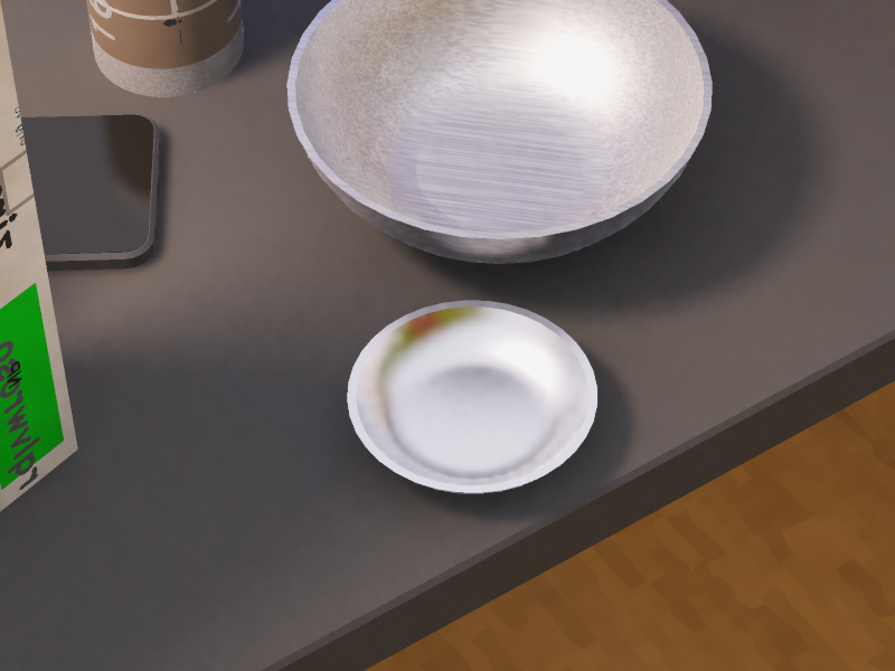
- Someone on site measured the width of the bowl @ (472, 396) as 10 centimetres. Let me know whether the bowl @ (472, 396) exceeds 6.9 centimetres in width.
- yes
